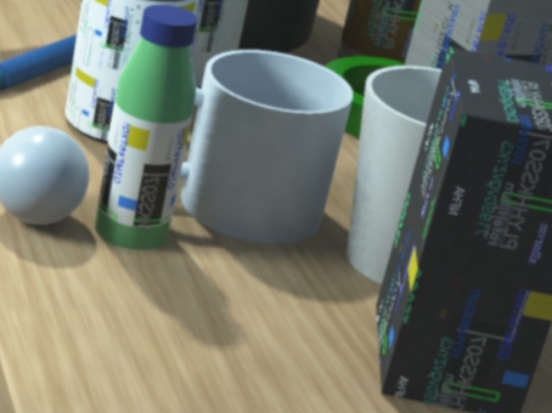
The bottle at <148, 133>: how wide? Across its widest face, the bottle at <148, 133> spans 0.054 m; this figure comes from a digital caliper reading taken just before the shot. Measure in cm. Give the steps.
Real span ≈ 5.4 cm (your figure)
No estimate is needed, so the answer is 5.4 cm.
